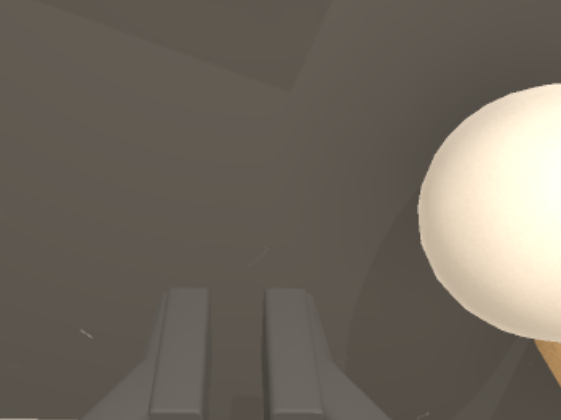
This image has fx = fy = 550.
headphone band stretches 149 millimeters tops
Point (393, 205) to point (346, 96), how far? 39 millimeters
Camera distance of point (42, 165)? 149 millimeters
